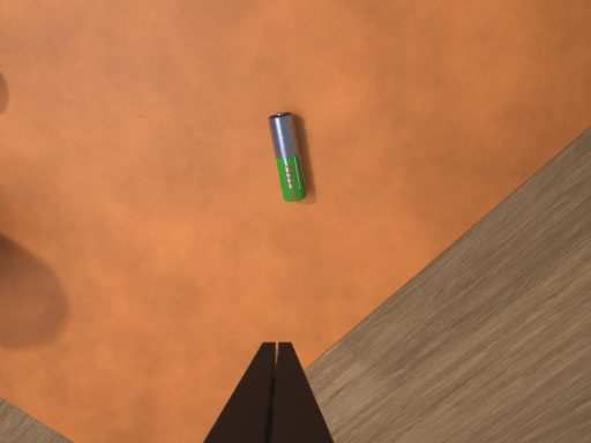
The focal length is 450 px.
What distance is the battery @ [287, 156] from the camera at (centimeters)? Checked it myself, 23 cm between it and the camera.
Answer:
The depth is 23 cm.
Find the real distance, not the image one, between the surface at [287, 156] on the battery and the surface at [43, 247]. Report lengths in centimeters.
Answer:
It comes to 16.3 cm.
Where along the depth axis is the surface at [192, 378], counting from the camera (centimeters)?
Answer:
30.5 cm.
